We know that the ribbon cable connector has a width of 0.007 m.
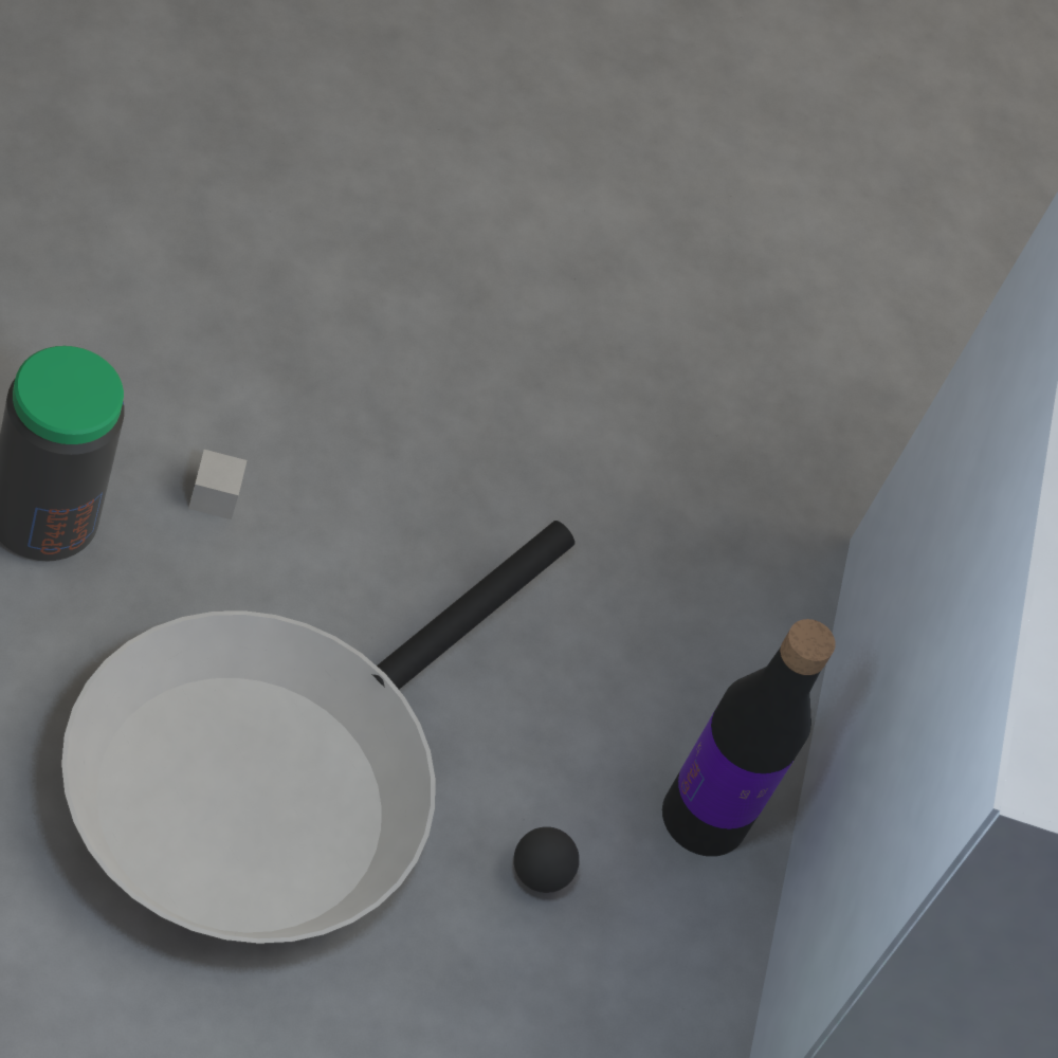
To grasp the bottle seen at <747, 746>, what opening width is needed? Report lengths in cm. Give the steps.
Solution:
Depth ≈ 199.2 cm
Edges: (713, 712), (794, 760)
Size in the image = √((794 - 713)² + (760 - 712)²) = 94 px
Focal length ≈ 3130 px
True size = depth × size in the image / focal length = 199.2 × 94 / 3130 = 6.0 cm
